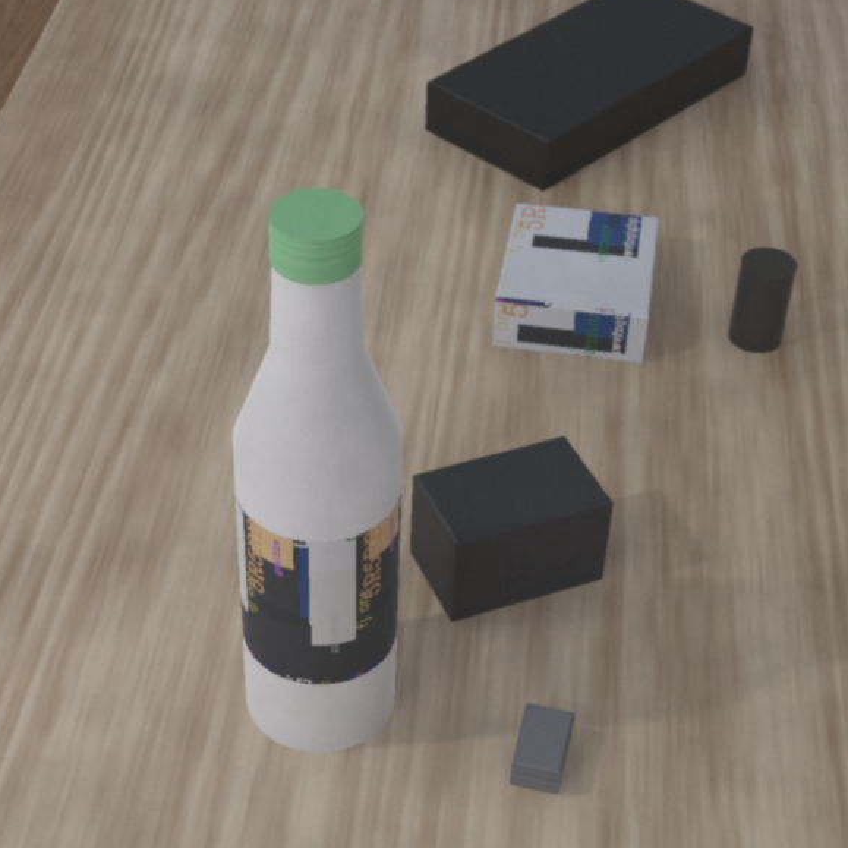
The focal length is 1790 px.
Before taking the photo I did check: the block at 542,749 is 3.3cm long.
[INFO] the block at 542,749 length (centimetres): 3.3
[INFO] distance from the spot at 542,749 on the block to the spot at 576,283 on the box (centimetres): 28.6
